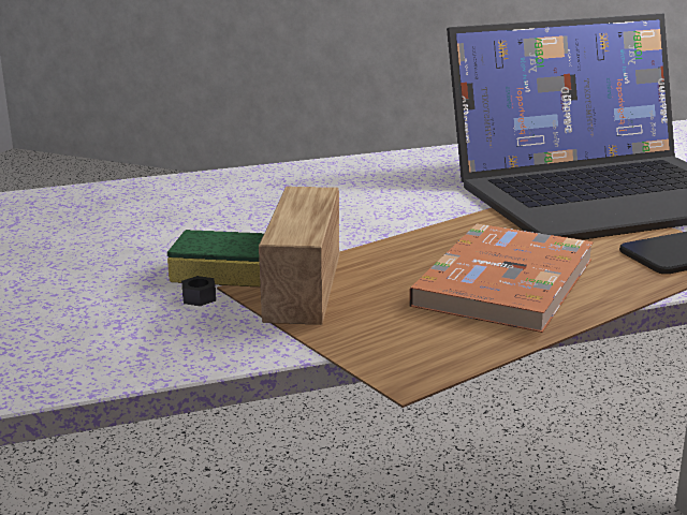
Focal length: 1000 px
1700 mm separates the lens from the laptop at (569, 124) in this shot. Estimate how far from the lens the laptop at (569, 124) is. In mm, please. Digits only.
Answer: 1700
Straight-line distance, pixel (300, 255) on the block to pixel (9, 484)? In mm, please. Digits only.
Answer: 1764
